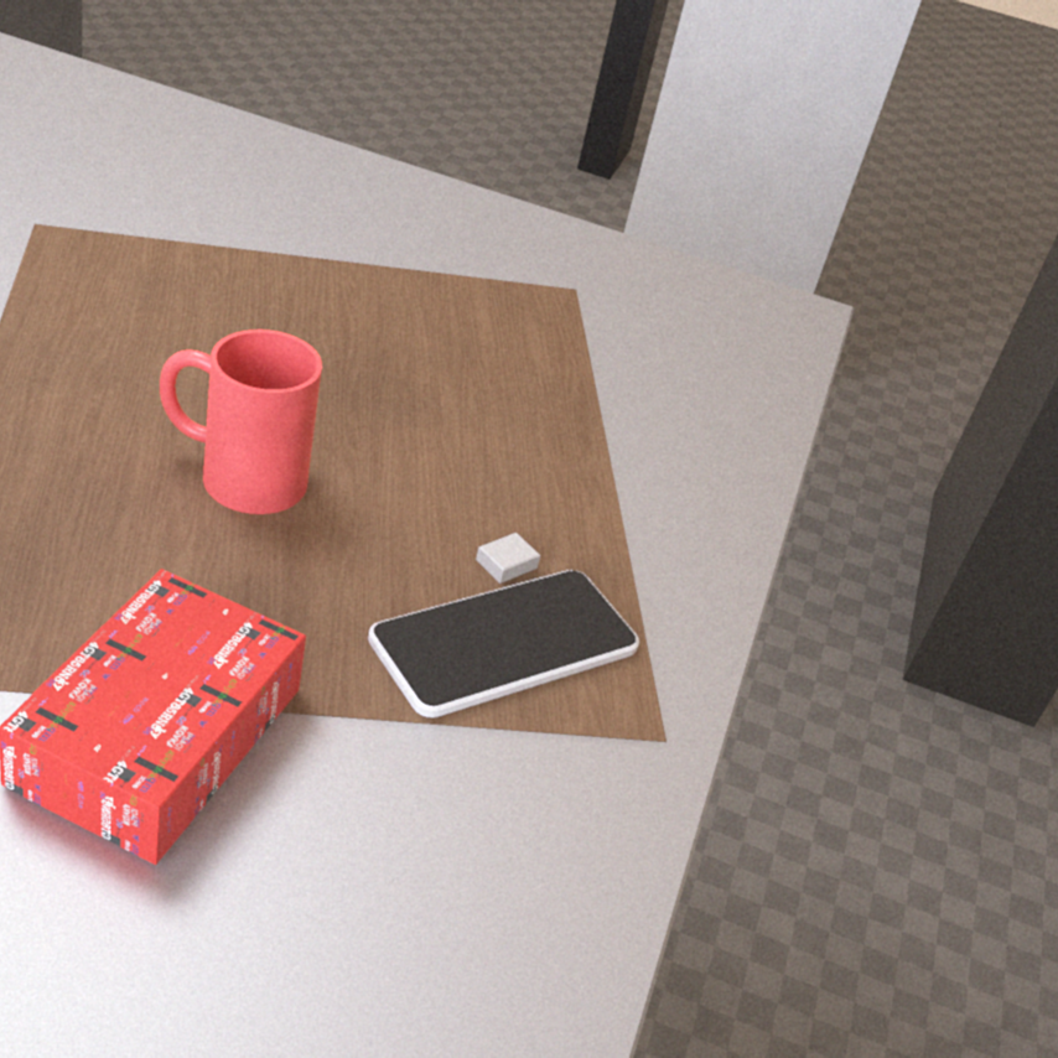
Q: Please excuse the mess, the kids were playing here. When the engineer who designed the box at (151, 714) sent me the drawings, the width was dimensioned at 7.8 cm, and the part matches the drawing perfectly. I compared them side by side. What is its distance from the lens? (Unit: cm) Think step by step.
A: Physical size ≈ 7.8 cm (from the question)
Opposite edges: (78, 649), (229, 773)
Apparent size = sqrt((229 - 78)^2 + (773 - 649)^2) = 195 px
Focal length ≈ 1470 px
Distance = focal length * physical size / apparent size = 1470 * 7.8 / 195 = 58.8 cm
